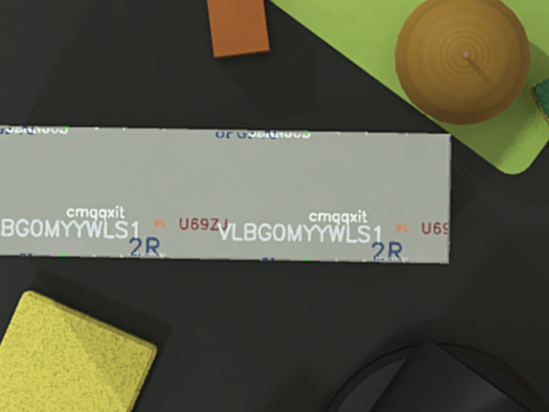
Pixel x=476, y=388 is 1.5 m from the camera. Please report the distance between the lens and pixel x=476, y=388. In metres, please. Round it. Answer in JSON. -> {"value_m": 1.5}
